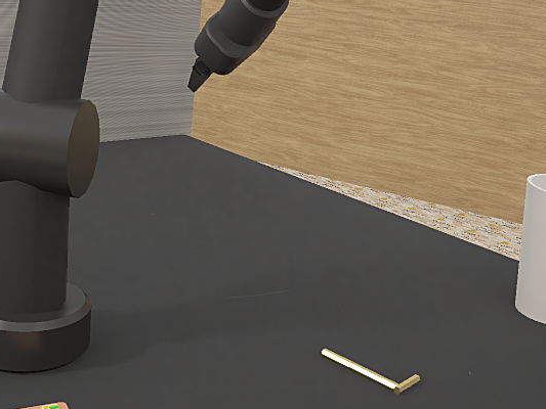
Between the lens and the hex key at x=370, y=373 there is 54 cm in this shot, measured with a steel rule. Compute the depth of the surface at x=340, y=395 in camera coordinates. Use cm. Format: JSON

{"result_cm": 51.8}

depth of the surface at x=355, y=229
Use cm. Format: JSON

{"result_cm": 83.9}

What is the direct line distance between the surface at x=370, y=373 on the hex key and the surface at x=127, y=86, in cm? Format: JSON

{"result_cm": 65}

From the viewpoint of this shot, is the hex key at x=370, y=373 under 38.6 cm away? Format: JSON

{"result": false}

